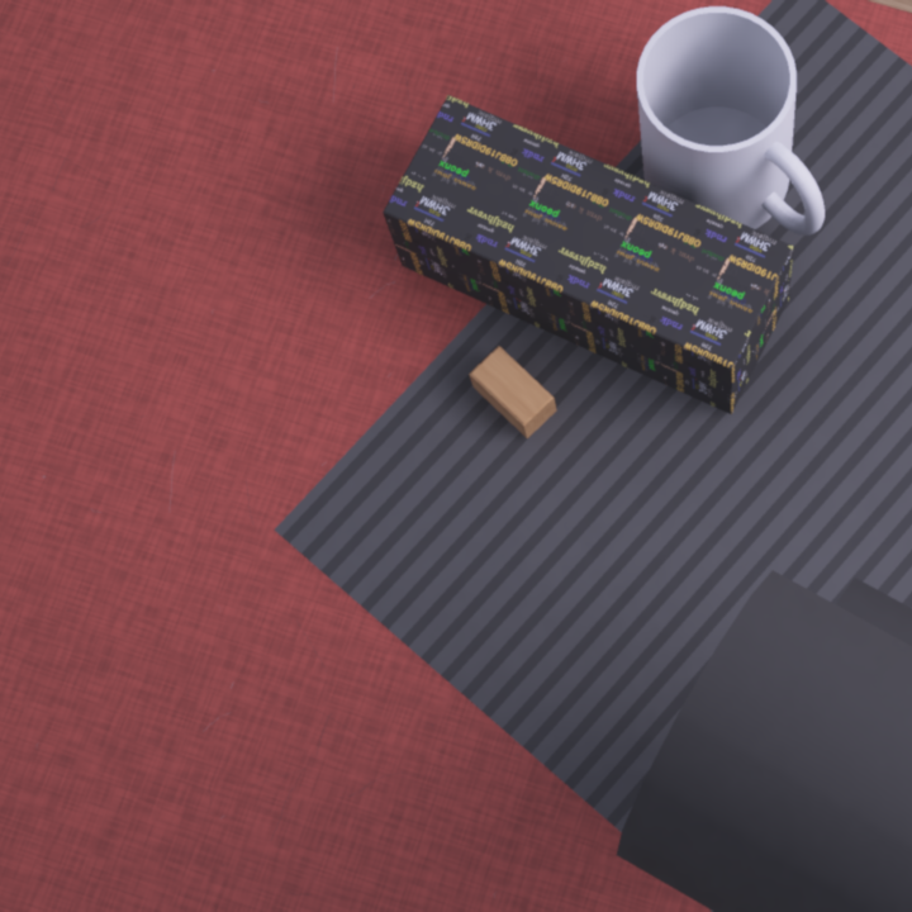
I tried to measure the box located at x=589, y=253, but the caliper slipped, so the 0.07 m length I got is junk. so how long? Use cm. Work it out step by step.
Distance ≈ 115.6 cm
Endpoints: (407, 170), (771, 334)
Span in the image = √((771 - 407)² + (334 - 170)²) = 399 px
Focal length ≈ 2290 px
Physical span = distance · span in the image / focal length = 115.6 · 399 / 2290 = 20.1 cm
